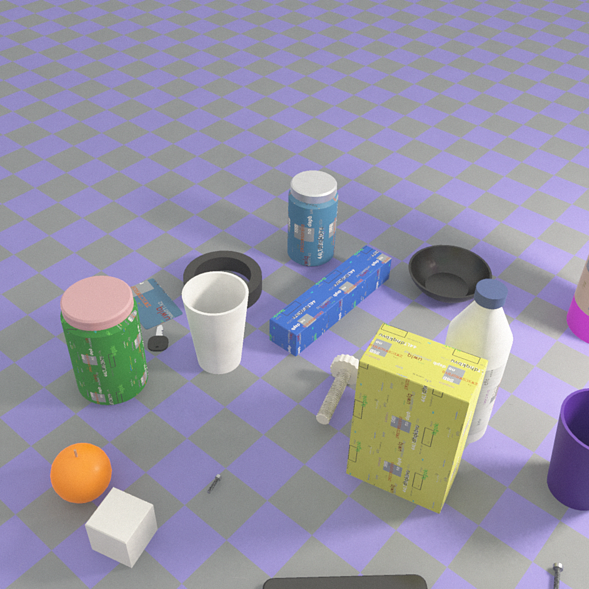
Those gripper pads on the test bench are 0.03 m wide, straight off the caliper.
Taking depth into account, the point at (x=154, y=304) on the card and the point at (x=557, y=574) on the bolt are 0.57 m apart.
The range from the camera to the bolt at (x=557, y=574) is 0.71 m.
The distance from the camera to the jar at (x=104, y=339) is 0.79 m.
